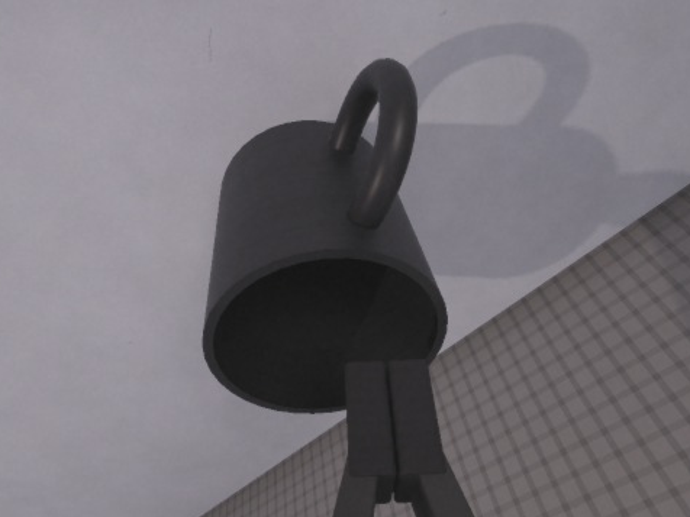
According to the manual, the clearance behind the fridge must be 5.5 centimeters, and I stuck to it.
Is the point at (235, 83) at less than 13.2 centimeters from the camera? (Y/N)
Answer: N.
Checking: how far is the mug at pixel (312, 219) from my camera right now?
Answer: The camera is 12.6 centimeters from the mug at pixel (312, 219).
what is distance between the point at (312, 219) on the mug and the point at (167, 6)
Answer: Straight line: 8.6 centimeters.
